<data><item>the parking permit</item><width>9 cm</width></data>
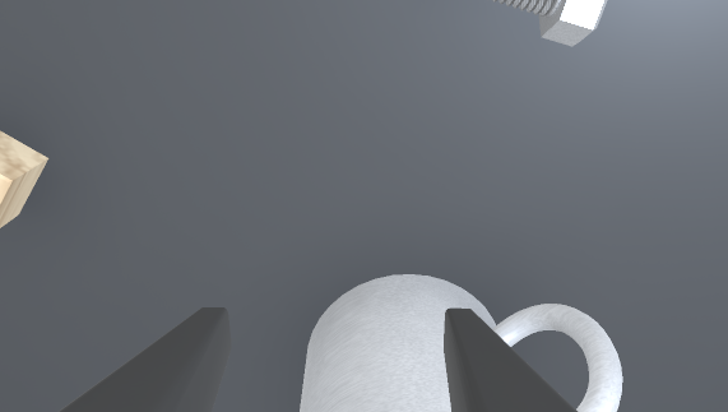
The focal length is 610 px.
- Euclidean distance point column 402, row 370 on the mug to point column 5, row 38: 18.4 cm
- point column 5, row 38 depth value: 22.4 cm
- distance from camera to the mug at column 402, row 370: 20 cm
